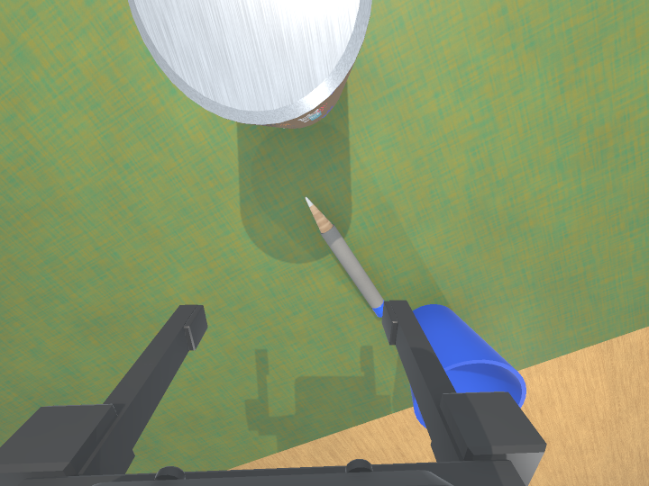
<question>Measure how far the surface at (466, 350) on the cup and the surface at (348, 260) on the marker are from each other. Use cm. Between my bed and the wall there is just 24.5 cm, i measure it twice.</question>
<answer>10.3 cm.</answer>
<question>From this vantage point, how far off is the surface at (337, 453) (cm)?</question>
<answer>155.5 cm.</answer>
